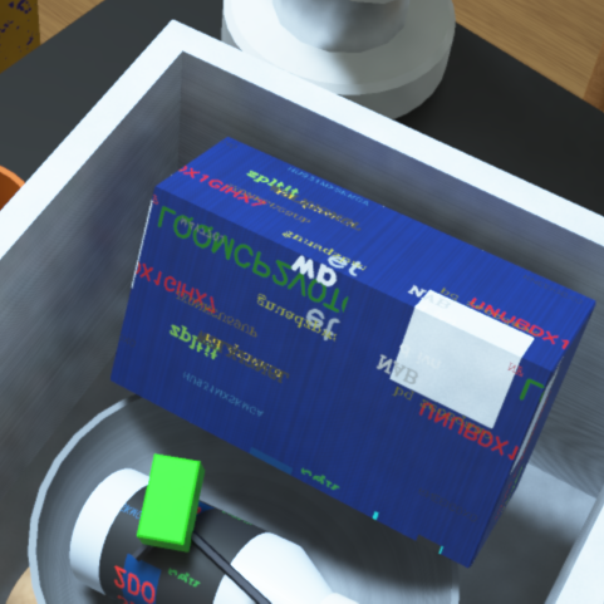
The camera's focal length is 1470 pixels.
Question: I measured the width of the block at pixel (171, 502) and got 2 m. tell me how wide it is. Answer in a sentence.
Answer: It looks closer to 2 cm, so I'd double-check that 2 m.

